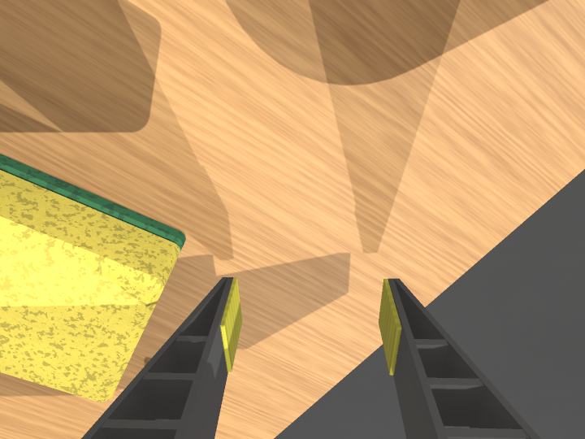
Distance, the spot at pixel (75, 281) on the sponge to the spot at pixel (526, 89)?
Somewhere around 5.1 inches.
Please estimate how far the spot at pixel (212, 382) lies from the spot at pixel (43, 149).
The distance is about 3.2 inches.
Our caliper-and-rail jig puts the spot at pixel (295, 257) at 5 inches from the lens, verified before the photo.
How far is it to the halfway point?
It works out to 2.5 inches.
